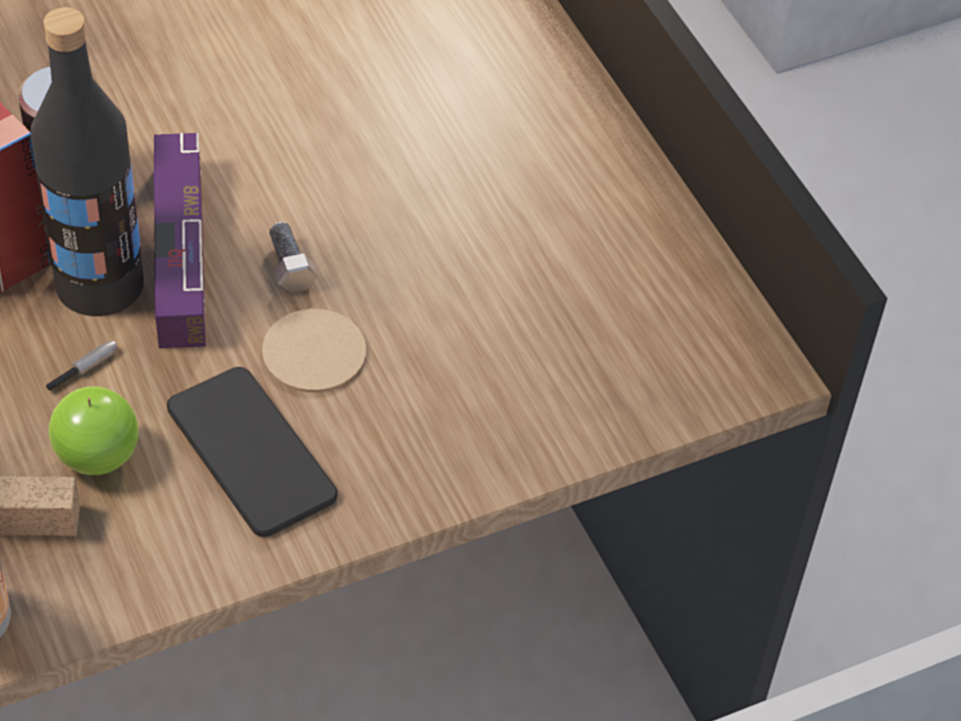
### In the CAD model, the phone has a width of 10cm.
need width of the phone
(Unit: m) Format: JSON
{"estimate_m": 0.1}

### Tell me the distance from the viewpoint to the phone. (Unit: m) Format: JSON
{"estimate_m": 2.3}

